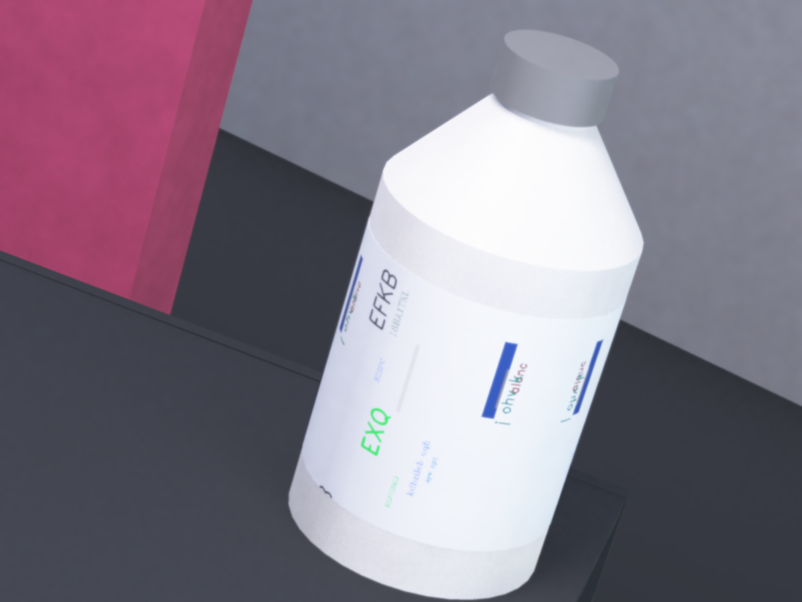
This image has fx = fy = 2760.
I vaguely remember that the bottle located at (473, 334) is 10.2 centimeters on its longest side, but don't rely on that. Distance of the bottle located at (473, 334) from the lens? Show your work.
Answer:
Physical size: about 14.8 cm
Edge pixels: (389, 585), (569, 38)
Size in the image = sqrt((569 - 389)^2 + (585 - 38)^2) = 576 px
Distance from the camera = focal length * physical size / size in the image = 2760 * 14.8 / 576 = 70.9 cm
